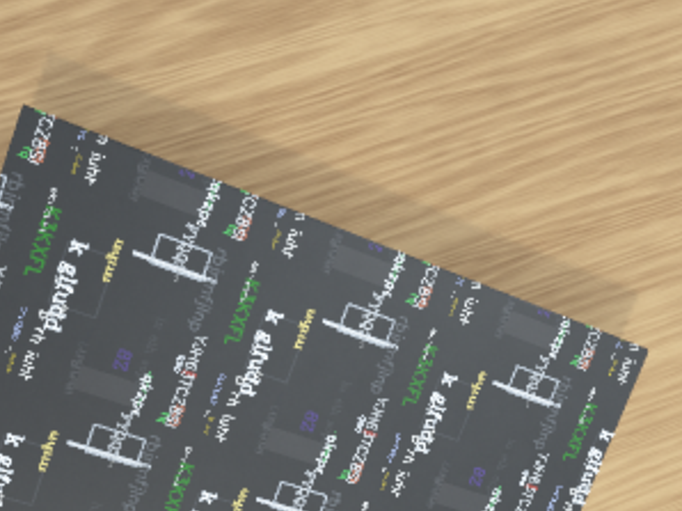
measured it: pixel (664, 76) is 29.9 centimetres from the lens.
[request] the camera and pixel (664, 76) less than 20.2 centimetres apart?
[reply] no
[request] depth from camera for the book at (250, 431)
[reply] about 25.3 centimetres
